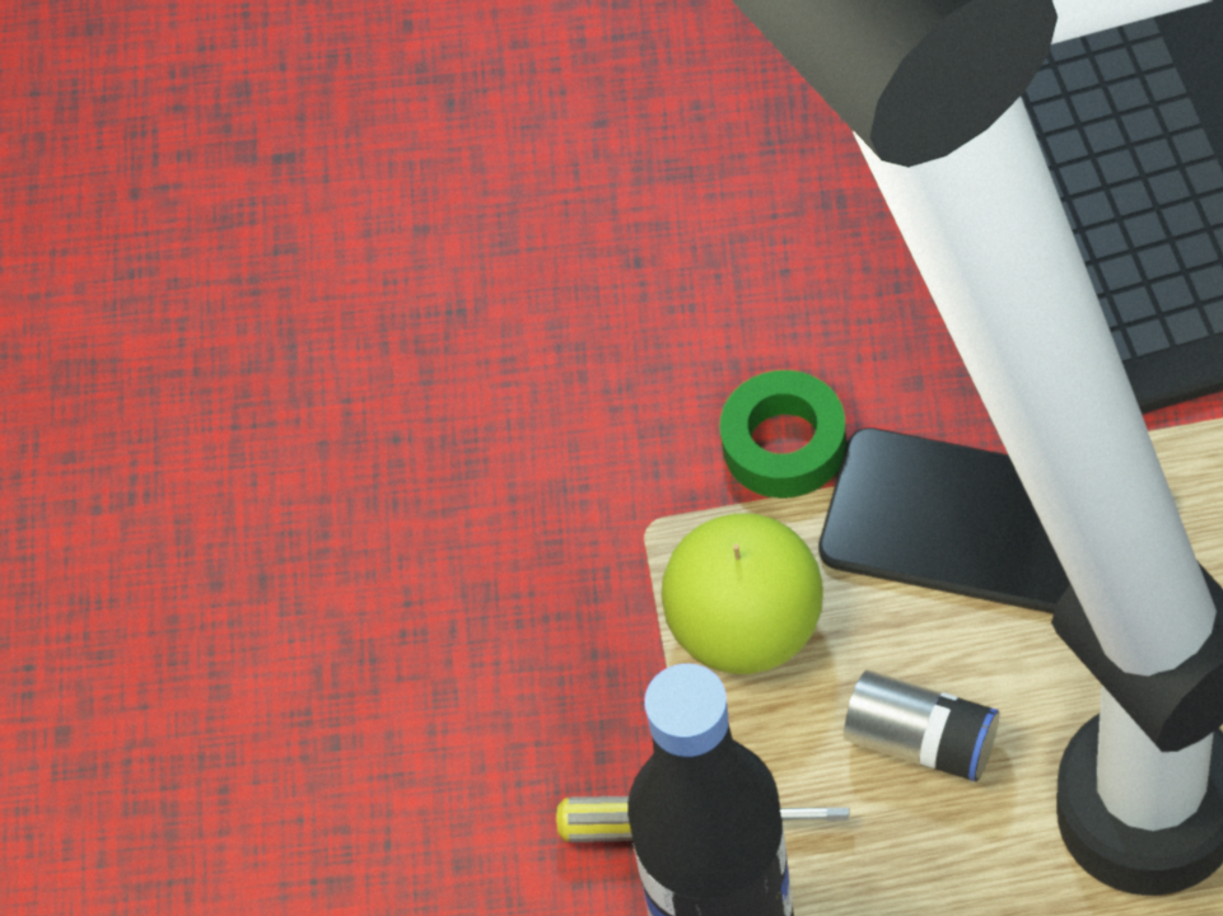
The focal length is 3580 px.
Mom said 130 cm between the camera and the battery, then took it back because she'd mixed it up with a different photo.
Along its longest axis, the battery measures 6 cm.
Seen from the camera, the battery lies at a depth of 154 cm.
